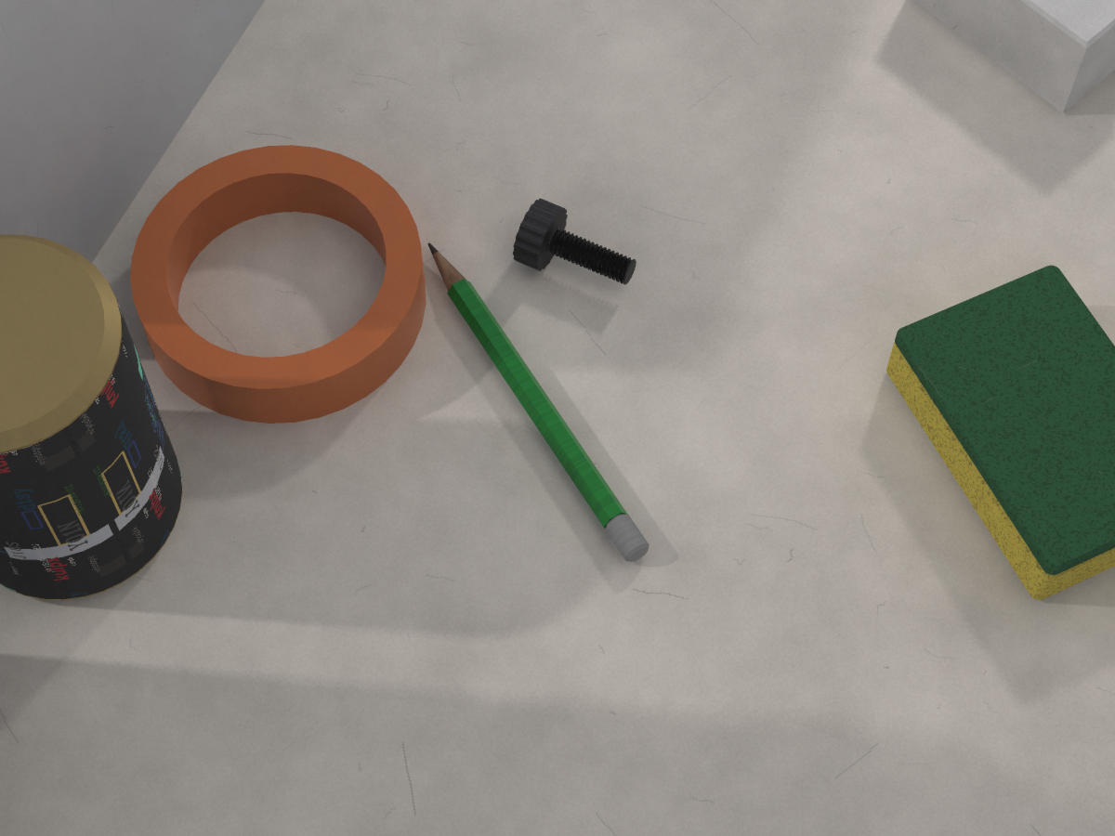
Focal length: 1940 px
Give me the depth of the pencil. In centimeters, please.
Along the camera's viewing axis, the pencil is 65.7 cm out.

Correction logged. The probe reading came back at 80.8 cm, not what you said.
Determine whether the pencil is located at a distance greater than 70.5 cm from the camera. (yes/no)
yes

